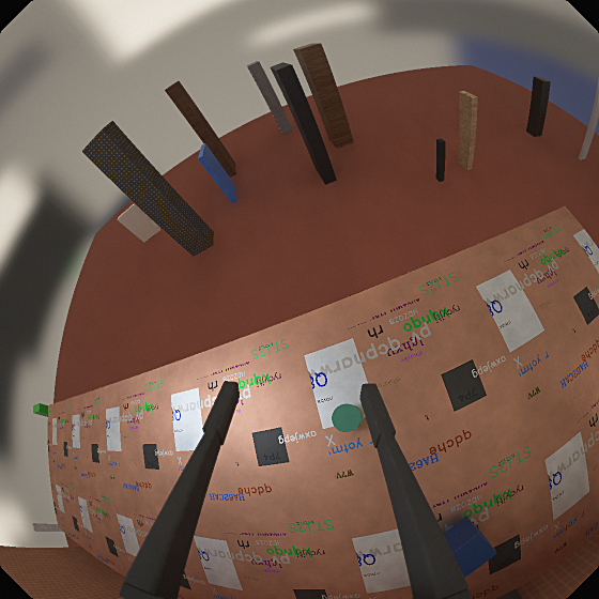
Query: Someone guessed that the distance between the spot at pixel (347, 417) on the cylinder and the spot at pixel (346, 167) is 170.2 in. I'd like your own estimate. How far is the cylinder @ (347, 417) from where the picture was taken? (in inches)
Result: The cylinder @ (347, 417) sits 11 in from the camera.
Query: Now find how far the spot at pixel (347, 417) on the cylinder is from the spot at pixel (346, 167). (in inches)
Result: The 3D distance between the spot at pixel (347, 417) on the cylinder and the spot at pixel (346, 167) comes to 85.2 in.
